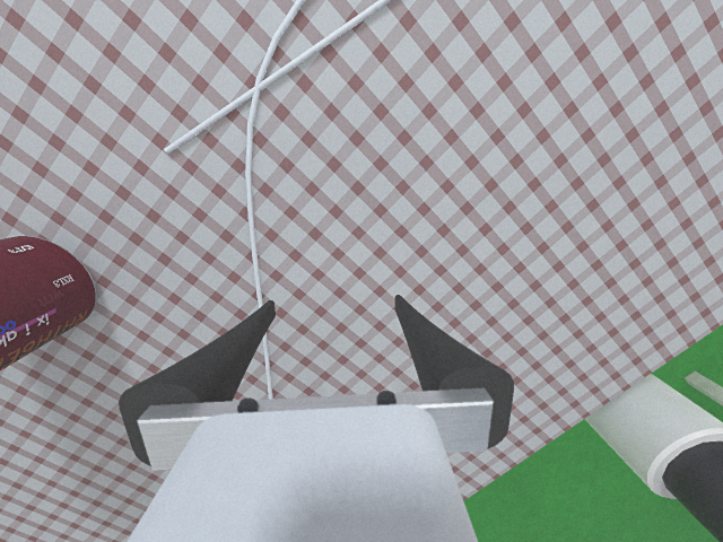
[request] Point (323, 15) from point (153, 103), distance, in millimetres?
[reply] Straight line: 107 mm.
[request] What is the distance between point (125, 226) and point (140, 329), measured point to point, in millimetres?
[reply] It comes to 76 mm.
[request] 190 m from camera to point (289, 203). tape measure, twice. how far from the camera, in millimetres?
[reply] 190 m can't be right. It looks like about 191 mm.
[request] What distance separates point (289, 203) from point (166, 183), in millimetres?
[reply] Roughly 75 mm.
